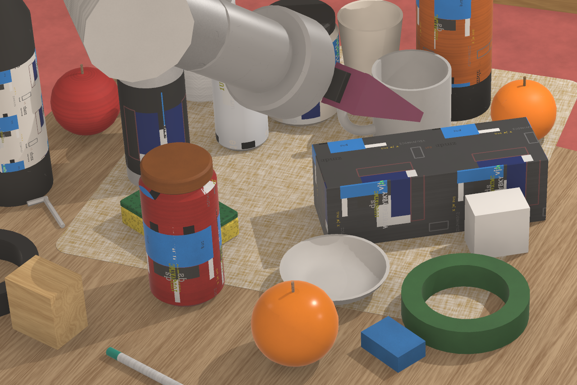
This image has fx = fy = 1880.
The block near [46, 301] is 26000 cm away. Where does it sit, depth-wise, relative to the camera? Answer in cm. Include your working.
26000 cm can't be right, so I'll go by the picture.
True size ≈ 6.7 cm
Endpoints: (9, 308), (84, 296)
Apparent size = √((84 − 9)² + (308 − 296)²) = 76 px
Depth = focal length × true size ÷ apparent size = 1880 × 6.7 ÷ 76 = 165.7 cm
